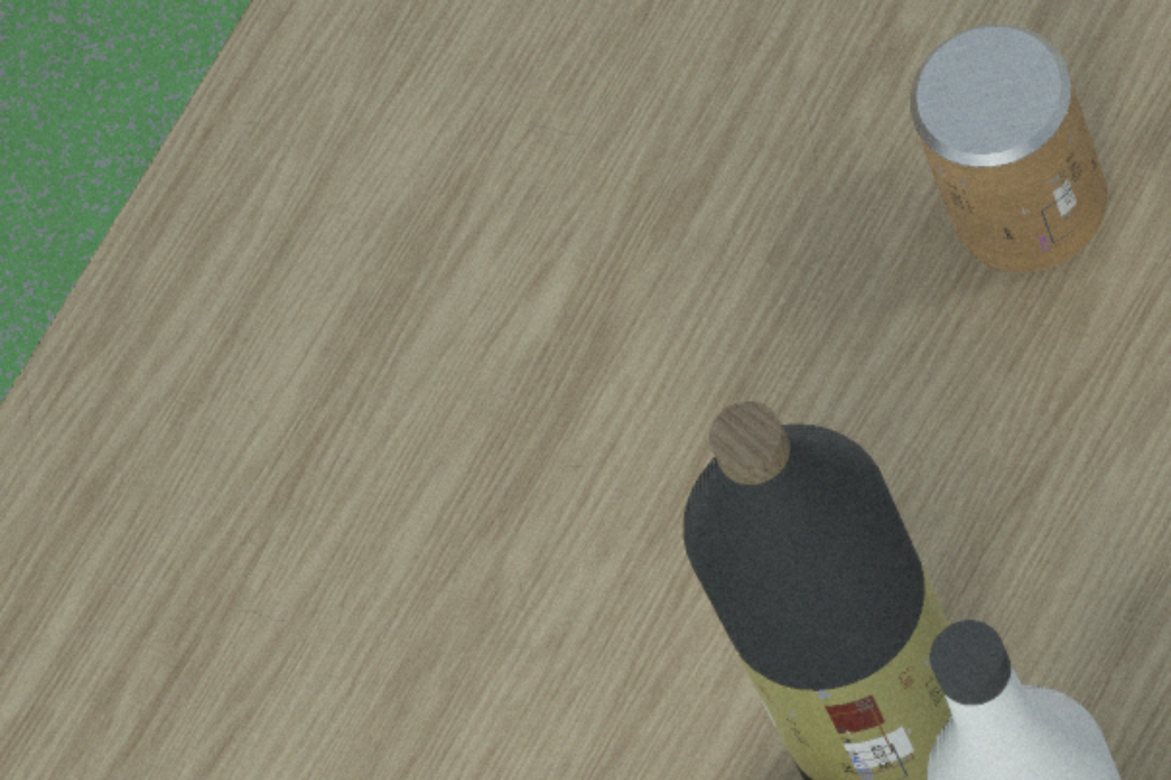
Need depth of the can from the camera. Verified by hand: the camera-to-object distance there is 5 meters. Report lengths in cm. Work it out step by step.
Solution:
Depth = 500.0 cm (as stated)
No estimate is needed, so the answer is 500.0 cm.
